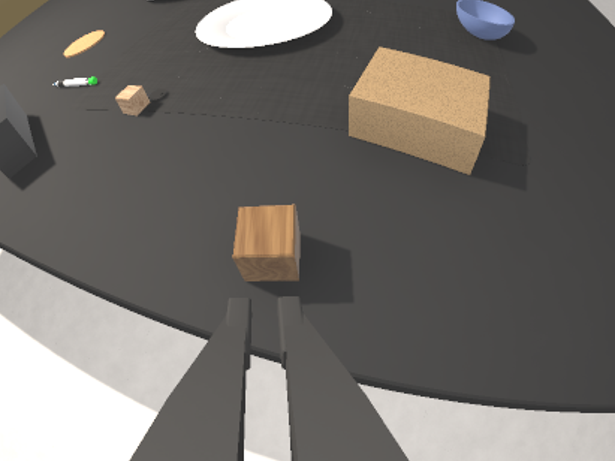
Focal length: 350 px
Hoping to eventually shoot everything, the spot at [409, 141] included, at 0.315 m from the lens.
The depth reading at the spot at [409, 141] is 0.26 m.
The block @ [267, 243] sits 0.196 m from the camera.
